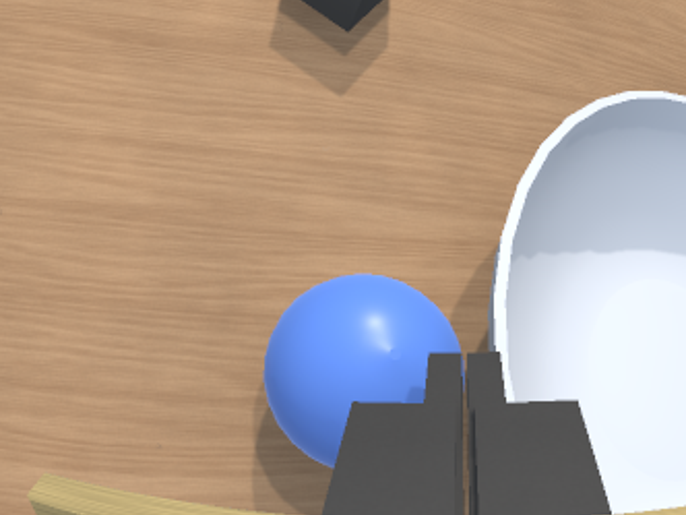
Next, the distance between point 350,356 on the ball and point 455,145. 0.106 m.
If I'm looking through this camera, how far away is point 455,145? 0.196 m.
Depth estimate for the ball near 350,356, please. 0.115 m.
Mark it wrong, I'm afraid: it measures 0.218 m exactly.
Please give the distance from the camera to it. 0.218 m.
